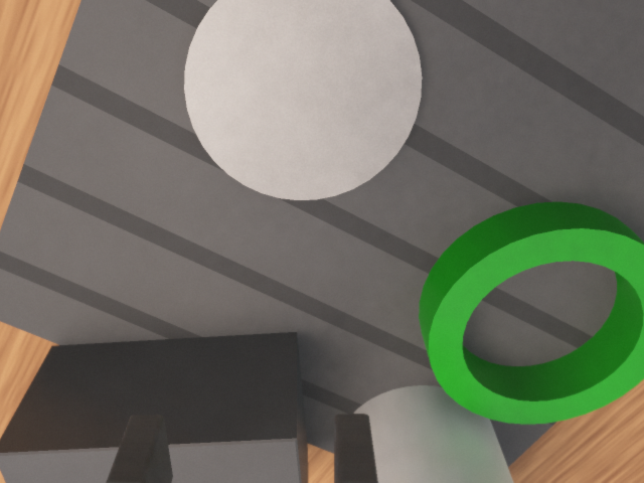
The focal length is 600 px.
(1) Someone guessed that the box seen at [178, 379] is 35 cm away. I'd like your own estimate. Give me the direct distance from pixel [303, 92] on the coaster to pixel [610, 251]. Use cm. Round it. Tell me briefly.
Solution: 14 cm
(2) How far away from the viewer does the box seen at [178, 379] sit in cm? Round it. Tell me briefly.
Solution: Estimated at 26 cm.
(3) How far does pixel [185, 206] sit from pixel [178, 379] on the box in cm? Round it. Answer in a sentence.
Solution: That's roughly 8 cm.
